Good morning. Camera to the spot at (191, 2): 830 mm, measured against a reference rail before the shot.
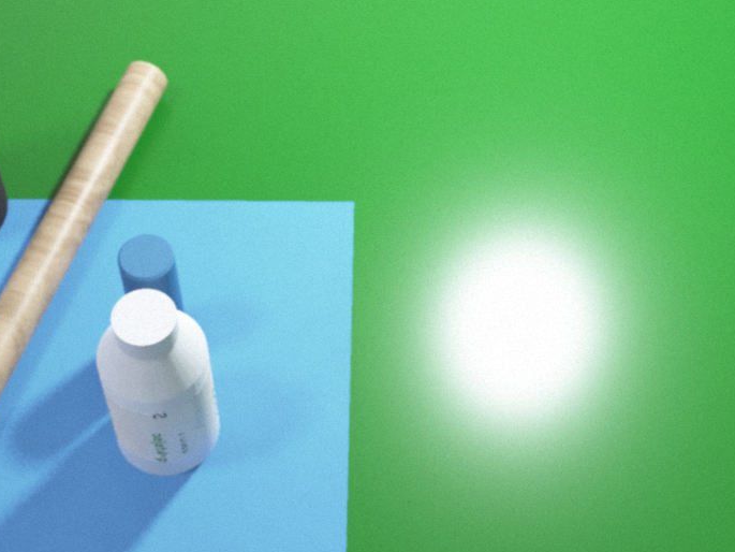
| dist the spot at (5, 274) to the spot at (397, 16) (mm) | 234 |
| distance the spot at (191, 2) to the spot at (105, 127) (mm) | 103 |
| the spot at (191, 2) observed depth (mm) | 830 |
